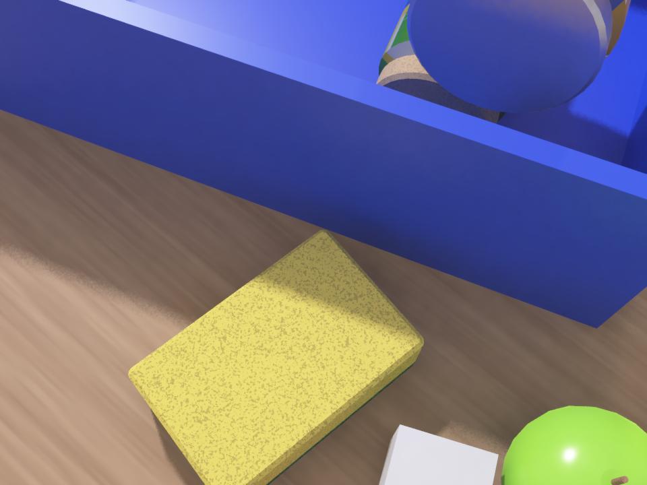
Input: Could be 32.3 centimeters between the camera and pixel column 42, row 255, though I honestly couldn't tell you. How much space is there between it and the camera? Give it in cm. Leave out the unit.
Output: 37.2
